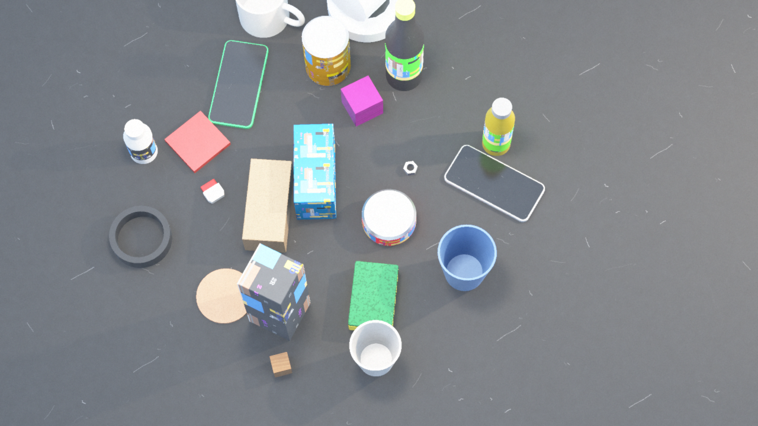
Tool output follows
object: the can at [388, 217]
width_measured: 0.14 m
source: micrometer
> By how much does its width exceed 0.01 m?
That would be 0.13 m.
